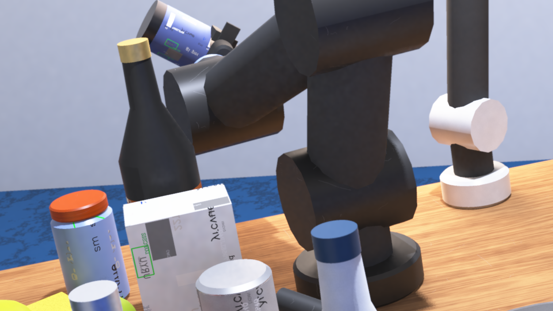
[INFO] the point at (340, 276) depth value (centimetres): 69.5
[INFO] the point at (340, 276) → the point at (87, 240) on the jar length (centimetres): 54.9
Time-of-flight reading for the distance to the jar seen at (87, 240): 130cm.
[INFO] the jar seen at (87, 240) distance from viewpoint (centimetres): 130
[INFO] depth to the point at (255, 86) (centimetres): 123.4
